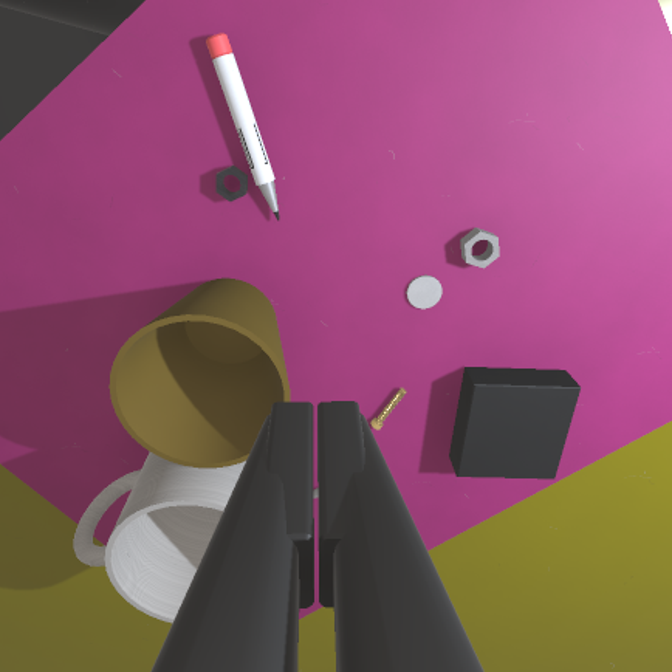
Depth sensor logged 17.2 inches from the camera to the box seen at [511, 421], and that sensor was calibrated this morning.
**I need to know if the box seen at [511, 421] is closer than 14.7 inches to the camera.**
No.

